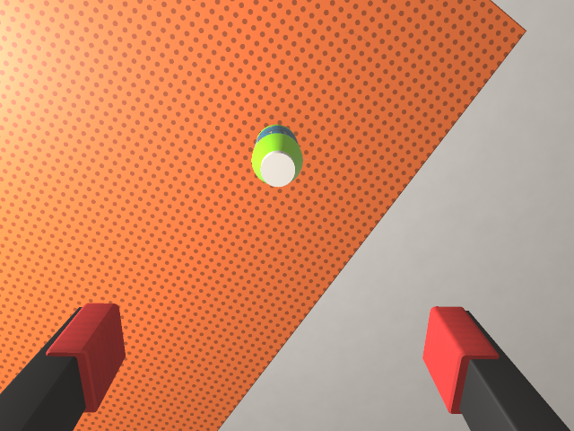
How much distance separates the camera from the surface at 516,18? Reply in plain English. Maybe 1073 mm.
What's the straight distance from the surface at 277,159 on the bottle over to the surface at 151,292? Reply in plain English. That's roughly 299 mm.
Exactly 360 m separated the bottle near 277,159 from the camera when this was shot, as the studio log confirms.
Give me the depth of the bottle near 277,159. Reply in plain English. Roughly 357 mm. The 360 m figure must have the wrong number or unit.
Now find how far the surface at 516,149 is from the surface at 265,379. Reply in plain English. Approximately 1055 mm.
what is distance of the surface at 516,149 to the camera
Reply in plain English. Approximately 1180 mm.
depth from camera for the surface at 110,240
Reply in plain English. Estimated at 525 mm.
